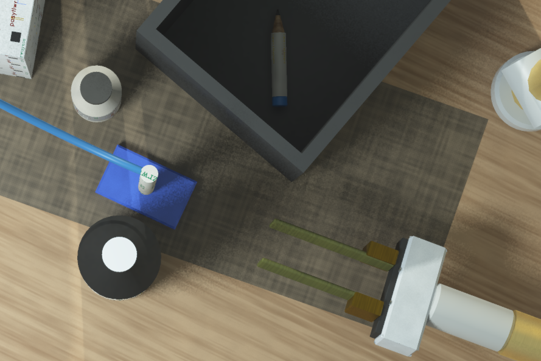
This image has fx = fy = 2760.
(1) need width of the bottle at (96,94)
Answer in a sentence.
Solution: The bottle at (96,94) measures 5 cm across.
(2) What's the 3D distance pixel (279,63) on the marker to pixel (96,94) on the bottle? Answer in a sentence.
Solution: As the crow flies, pixel (279,63) on the marker to pixel (96,94) on the bottle is 20 cm.
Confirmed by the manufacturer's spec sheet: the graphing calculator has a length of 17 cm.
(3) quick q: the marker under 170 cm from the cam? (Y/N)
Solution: N.
